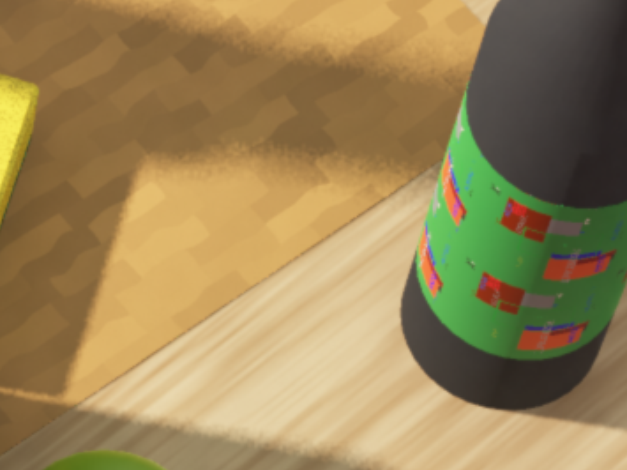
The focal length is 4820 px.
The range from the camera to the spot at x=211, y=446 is 6 feet.
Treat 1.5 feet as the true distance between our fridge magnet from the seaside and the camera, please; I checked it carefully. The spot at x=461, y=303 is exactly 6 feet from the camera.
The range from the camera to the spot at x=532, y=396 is 6 feet.
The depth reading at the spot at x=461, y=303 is 6 feet.
